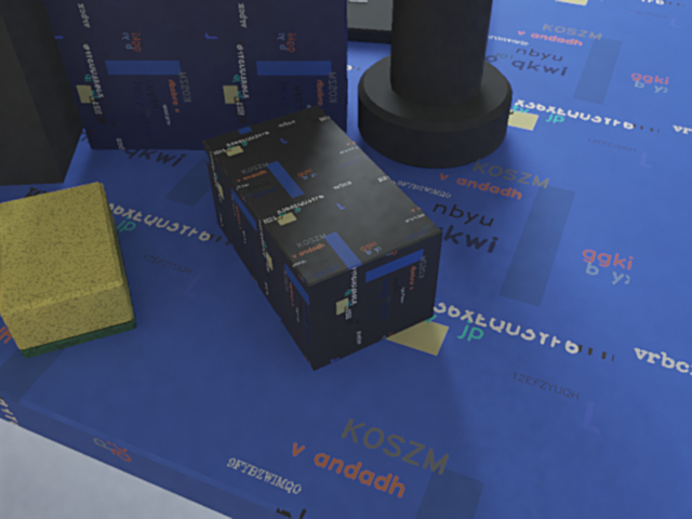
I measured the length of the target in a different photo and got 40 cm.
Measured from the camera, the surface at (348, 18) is 58 cm away.
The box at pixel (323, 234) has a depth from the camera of 31.9 cm.
